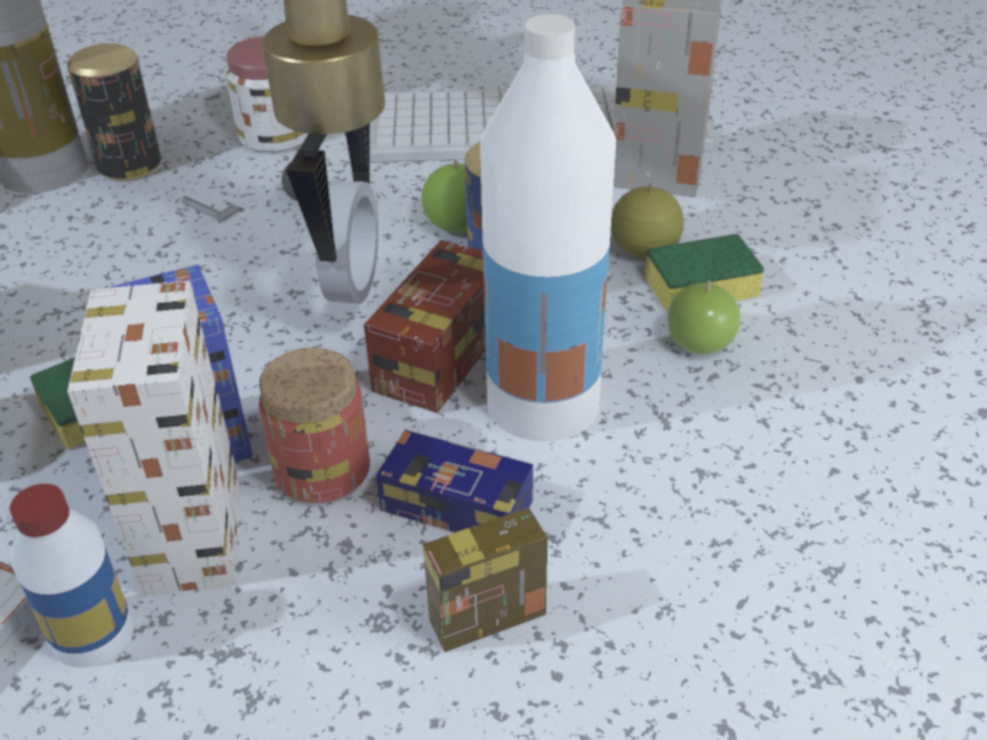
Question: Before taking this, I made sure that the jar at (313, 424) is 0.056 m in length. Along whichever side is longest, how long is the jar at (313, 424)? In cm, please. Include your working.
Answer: Physical span = 5.6 cm (given)
No estimate is needed, so the answer is 5.6 cm.
